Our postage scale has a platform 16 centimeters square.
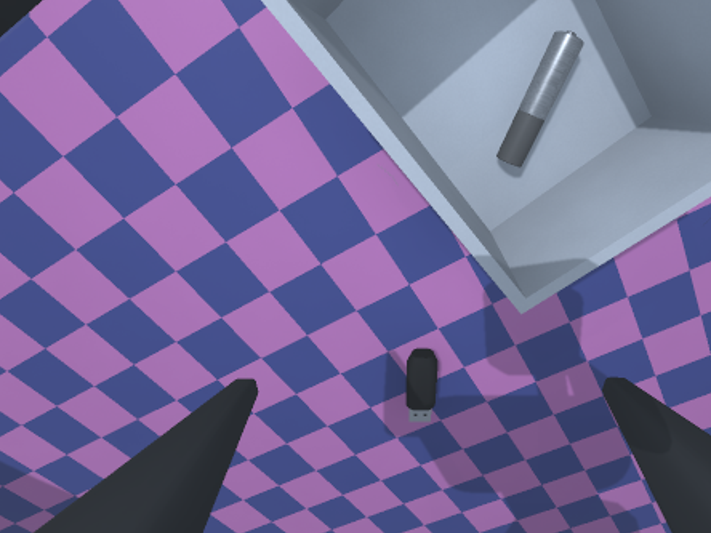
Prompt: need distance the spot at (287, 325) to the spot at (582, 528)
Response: approx. 26.1 centimeters

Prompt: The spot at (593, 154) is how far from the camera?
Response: approx. 13 centimeters

